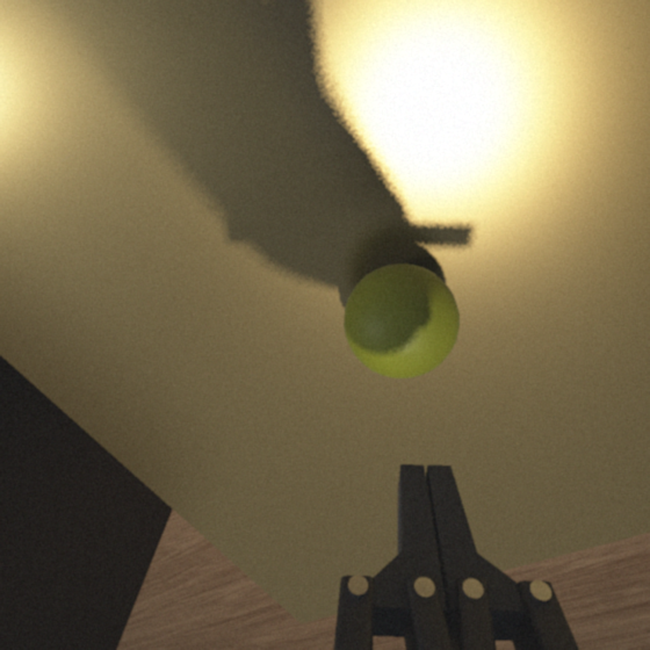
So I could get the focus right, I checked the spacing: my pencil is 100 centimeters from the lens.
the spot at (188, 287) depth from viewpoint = 28 centimeters
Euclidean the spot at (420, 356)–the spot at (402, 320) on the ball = 1.9 centimeters
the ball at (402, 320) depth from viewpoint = 22 centimeters
